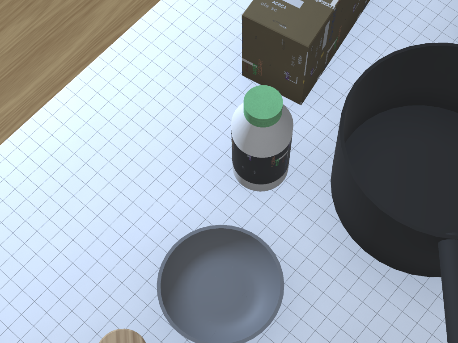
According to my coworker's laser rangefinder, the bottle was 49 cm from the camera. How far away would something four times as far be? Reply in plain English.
It works out to 196 cm.
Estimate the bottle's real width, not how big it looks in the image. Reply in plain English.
3.8 cm
